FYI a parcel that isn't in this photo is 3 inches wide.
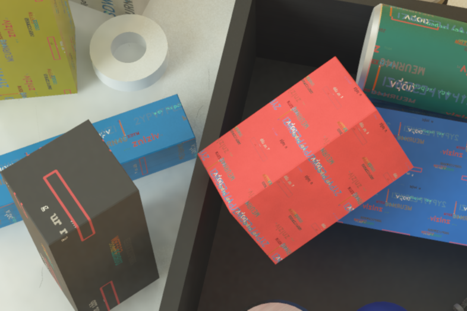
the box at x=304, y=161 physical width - 4.9 inches
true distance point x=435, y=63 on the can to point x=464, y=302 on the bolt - 8.1 inches
